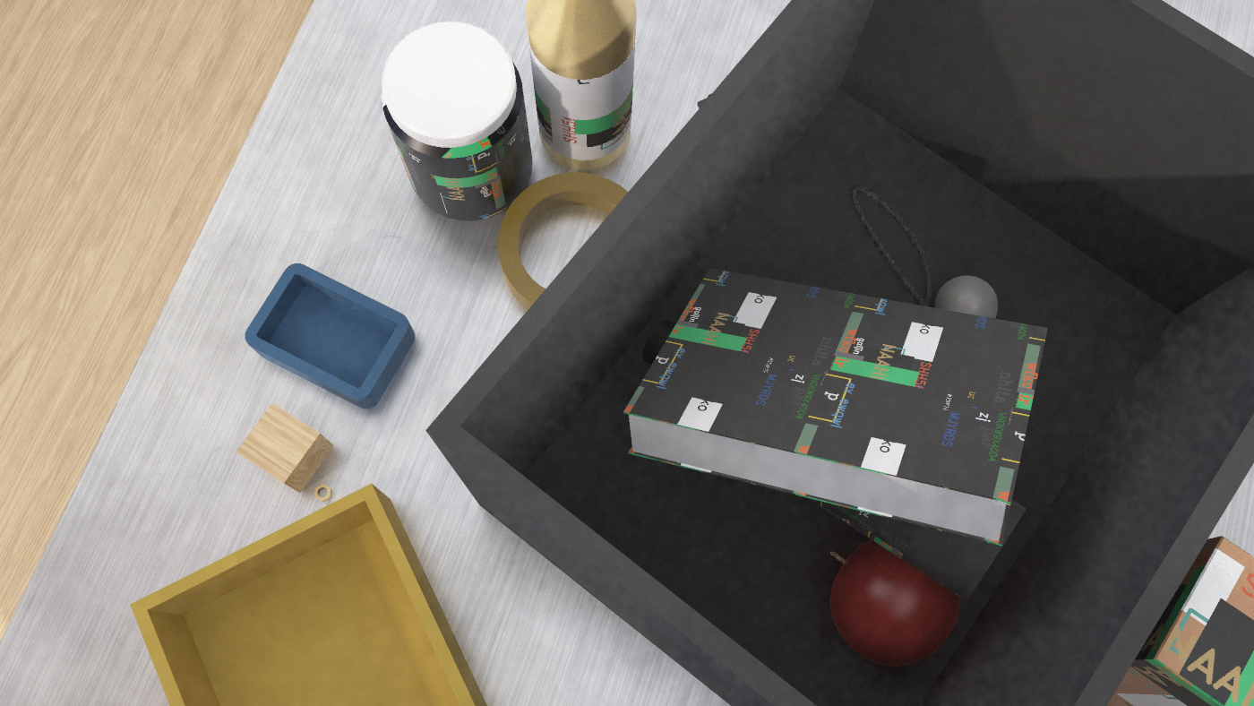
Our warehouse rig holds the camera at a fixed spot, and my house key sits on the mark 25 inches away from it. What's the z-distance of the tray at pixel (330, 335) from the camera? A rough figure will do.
Approx. 28 inches.
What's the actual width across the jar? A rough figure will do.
Approx. 3 inches.
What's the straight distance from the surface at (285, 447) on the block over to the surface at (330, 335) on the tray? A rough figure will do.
Approx. 4 inches.
